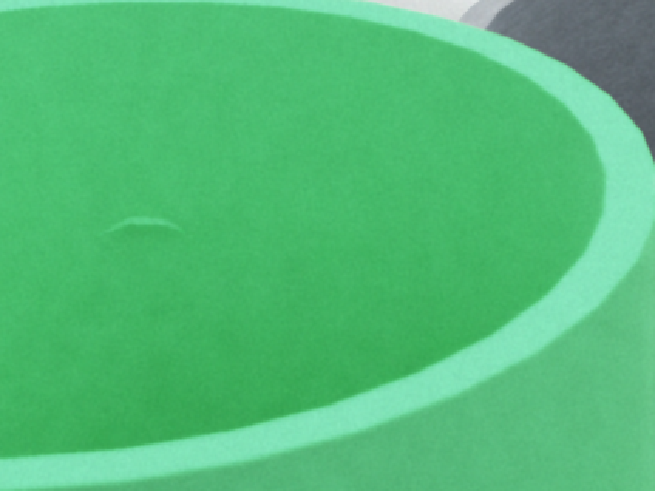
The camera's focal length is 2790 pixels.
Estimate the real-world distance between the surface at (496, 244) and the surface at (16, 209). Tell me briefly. Looks like 1.4 inches.
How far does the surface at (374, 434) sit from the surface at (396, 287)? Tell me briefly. It comes to 2.3 inches.
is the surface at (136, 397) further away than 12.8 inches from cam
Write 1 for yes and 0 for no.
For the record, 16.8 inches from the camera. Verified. 1
